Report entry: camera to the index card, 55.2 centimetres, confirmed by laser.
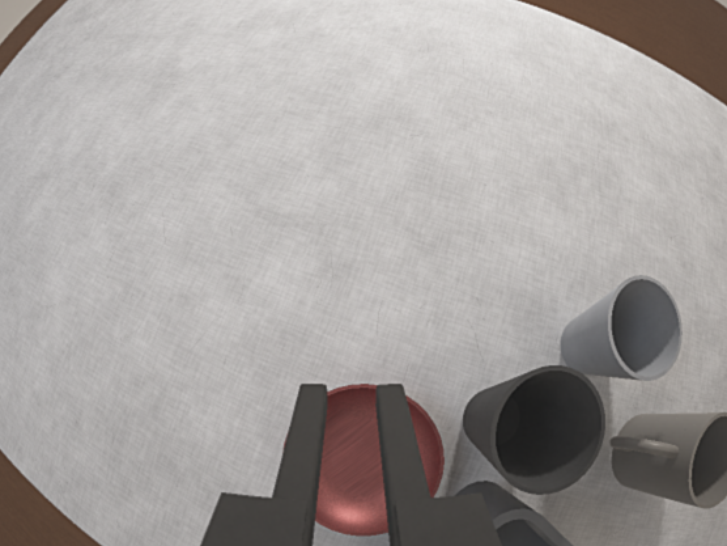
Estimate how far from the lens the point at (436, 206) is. 35.2 centimetres
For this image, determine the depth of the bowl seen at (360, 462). 28.2 centimetres
